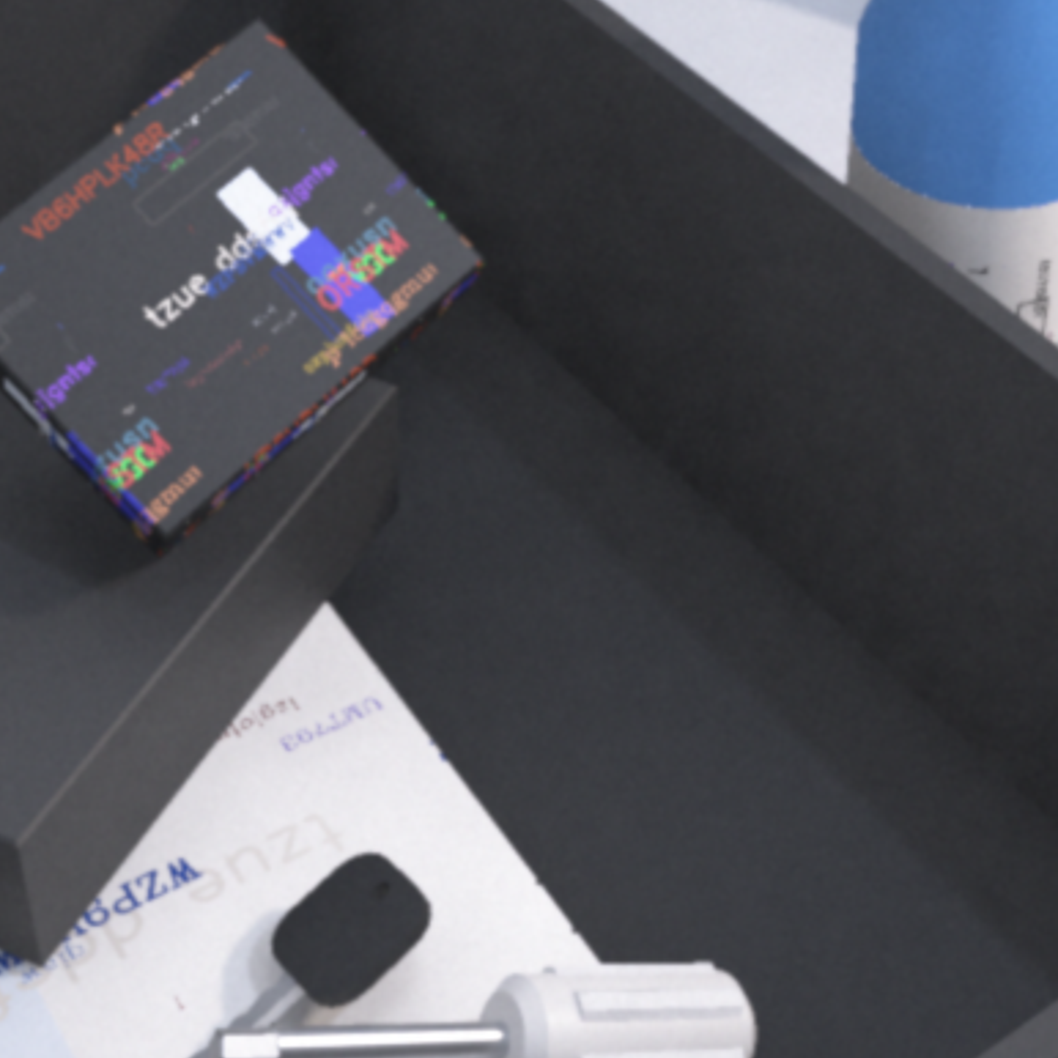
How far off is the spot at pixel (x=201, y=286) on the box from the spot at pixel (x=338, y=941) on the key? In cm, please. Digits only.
13
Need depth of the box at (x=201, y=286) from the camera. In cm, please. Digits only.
46.1
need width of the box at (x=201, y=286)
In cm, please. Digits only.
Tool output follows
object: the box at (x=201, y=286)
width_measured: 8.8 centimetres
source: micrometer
8.8
